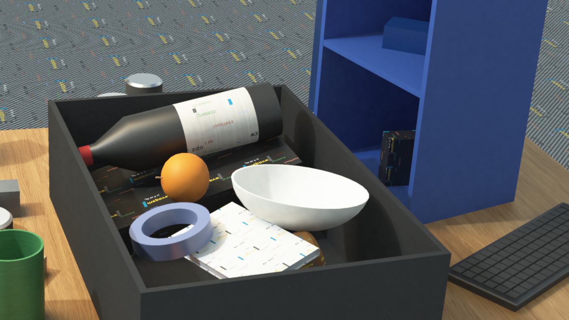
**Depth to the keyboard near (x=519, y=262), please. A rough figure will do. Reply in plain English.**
The depth of the keyboard near (x=519, y=262) is 1.8 meters.

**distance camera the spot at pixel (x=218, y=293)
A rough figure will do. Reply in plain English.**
The distance between the lens and the spot at pixel (x=218, y=293) is 1.4 meters.

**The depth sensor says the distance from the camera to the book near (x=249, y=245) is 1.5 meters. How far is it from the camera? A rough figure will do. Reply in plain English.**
The camera depth at the book near (x=249, y=245) is 1.5 meters.

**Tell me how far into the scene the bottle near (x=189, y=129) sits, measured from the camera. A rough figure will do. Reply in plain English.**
The z-distance from the camera to the bottle near (x=189, y=129) is 1.7 meters.

